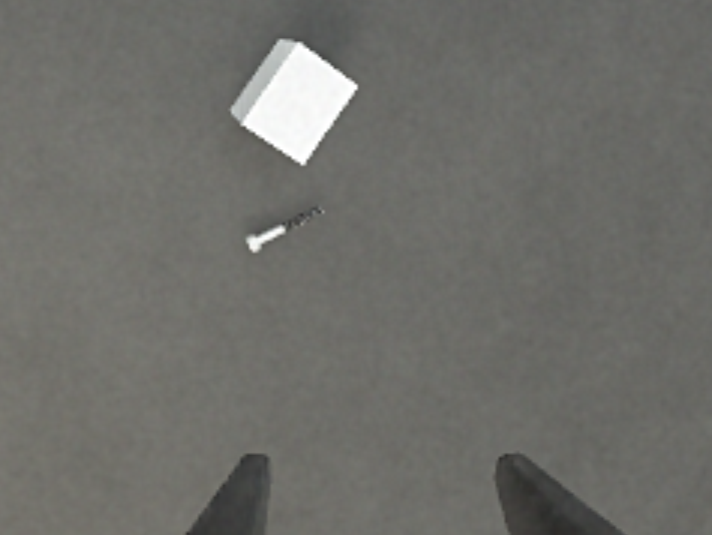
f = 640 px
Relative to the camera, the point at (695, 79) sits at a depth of 9 inches.
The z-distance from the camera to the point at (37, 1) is 5.8 inches.
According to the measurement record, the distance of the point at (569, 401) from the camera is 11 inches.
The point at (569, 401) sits 11 inches from the camera.
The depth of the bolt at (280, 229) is 7.8 inches.
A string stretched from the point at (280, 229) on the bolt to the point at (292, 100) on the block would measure 1.9 inches.
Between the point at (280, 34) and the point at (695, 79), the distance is 7 inches.
